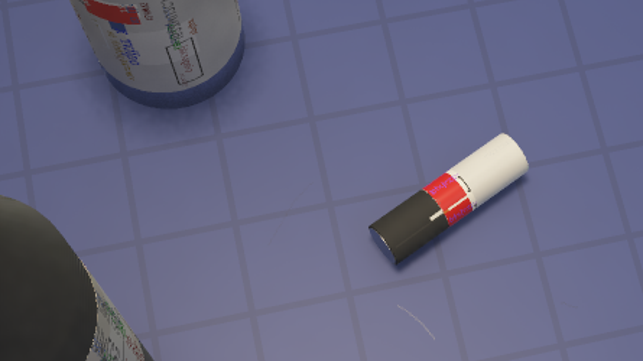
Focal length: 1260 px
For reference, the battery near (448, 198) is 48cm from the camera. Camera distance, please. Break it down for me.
Distance = 48.0 cm, as given
Answer: 48.0 cm
